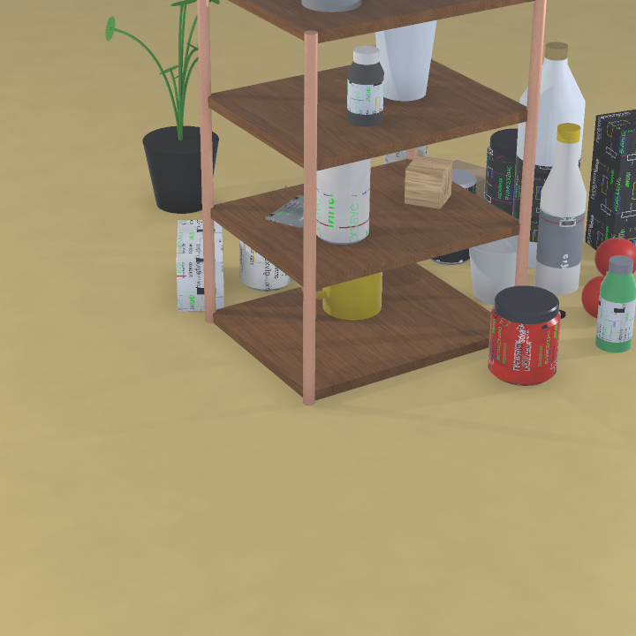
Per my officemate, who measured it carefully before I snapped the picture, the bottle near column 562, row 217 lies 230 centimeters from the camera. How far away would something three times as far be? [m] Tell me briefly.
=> It works out to 6.9m.
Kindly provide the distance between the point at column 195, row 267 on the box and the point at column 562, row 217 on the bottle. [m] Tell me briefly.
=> Straight line: 0.49m.
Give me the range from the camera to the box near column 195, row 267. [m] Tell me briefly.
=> 2.28m from the camera.
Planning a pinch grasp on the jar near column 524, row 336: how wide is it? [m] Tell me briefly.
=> 0.08m
